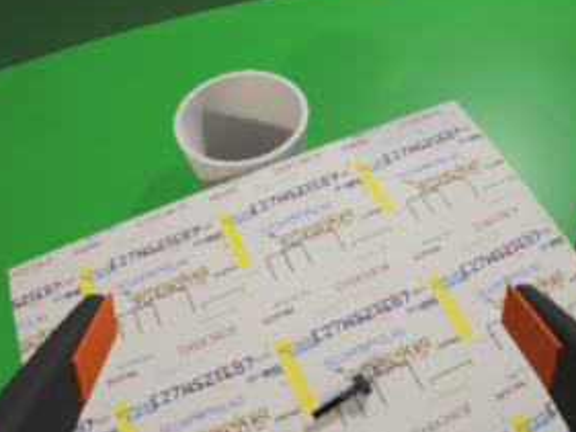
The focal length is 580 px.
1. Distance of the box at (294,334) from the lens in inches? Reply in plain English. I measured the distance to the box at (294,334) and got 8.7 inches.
No need to estimate: it's 8.7 inches.
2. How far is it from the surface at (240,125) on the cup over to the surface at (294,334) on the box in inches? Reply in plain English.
Straight line: 6 inches.
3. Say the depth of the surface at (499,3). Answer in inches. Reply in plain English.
Depth: 18 inches.
